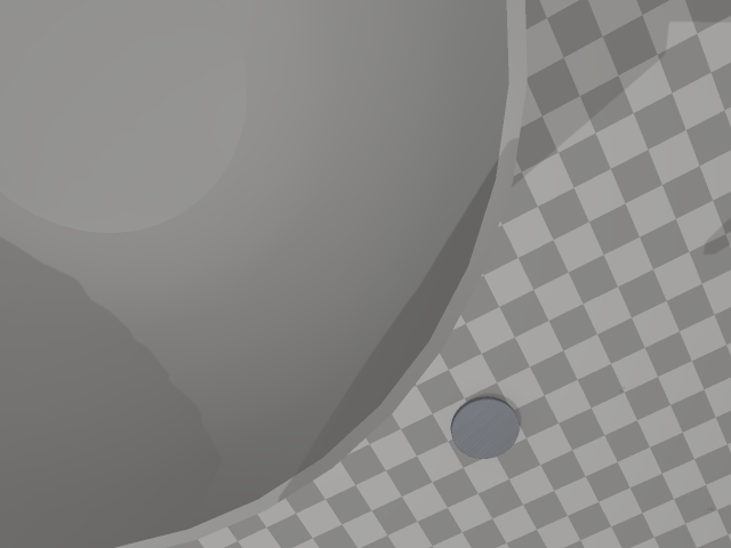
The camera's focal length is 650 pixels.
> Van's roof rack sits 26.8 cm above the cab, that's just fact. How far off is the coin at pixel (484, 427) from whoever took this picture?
19.9 cm
